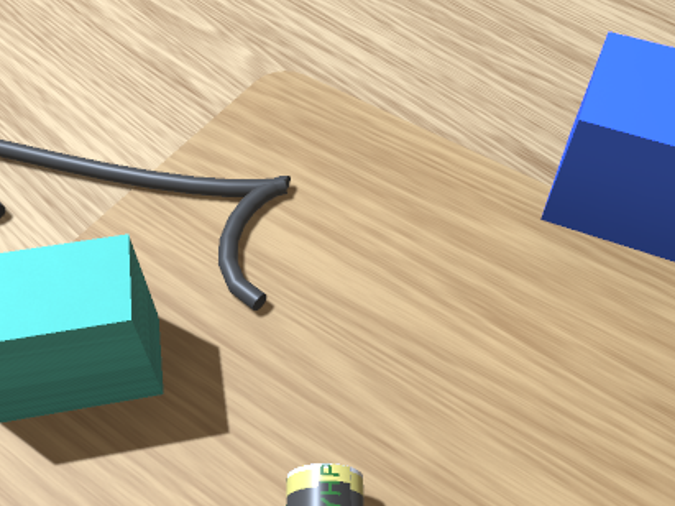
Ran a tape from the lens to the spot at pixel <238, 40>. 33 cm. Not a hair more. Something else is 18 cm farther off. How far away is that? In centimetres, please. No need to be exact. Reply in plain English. That would be 51 cm.
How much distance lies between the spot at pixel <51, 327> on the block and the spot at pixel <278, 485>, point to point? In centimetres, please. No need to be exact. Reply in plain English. 8 cm
